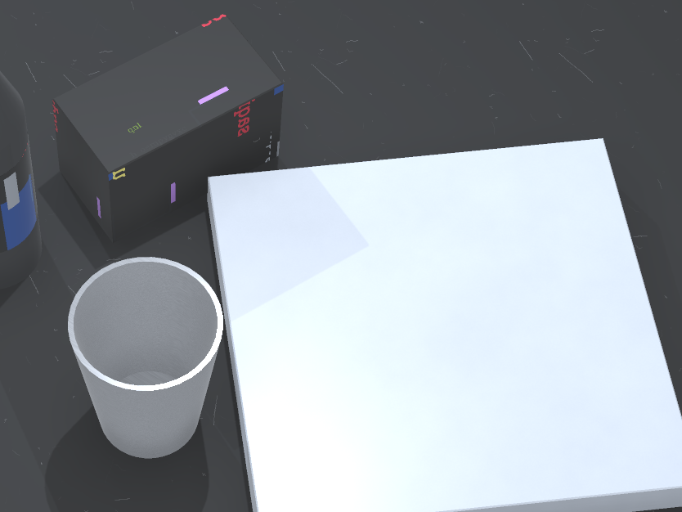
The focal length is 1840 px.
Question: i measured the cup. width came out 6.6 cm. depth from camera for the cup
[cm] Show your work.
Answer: Actual span ≈ 6.6 cm (from the question)
Edge pixels: (84, 379), (223, 328)
Apparent span = √((223 − 84)² + (379 − 328)²) = 148 px
Distance = focal length × actual span ÷ apparent span = 1840 × 6.6 ÷ 148 = 82.1 cm
